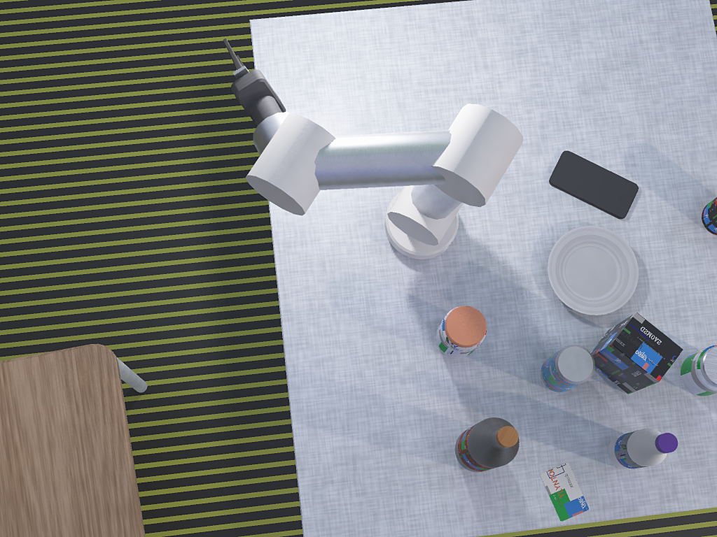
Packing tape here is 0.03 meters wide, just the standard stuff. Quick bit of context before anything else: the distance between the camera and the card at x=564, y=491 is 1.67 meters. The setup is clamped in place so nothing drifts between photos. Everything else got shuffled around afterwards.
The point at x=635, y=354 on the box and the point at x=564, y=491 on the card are 0.25 meters apart.
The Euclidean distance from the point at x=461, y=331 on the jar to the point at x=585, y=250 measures 0.28 meters.
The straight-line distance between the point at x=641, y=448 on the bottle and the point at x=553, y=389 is 0.18 meters.
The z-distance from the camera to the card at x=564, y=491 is 1.67 meters.
